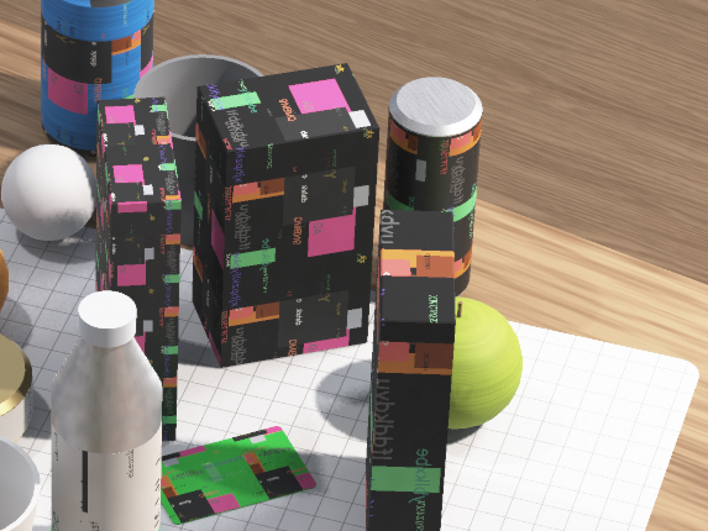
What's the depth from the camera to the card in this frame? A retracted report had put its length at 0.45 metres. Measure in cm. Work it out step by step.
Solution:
Actual size ≈ 8.2 cm
Edges: (161, 493), (298, 455)
Size in the image = √((298 − 161)² + (493 − 455)²) = 142 px
Focal length ≈ 4420 px
Distance = focal length × actual size ÷ size in the image = 4420 × 8.2 ÷ 142 = 255.2 cm
